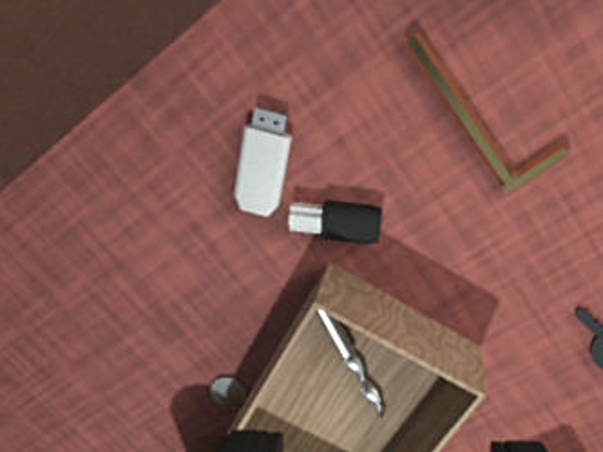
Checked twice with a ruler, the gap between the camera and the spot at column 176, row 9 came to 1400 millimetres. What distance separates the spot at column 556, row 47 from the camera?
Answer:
317 millimetres.
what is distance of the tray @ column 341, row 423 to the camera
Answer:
421 millimetres.
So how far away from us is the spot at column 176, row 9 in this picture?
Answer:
1400 millimetres.
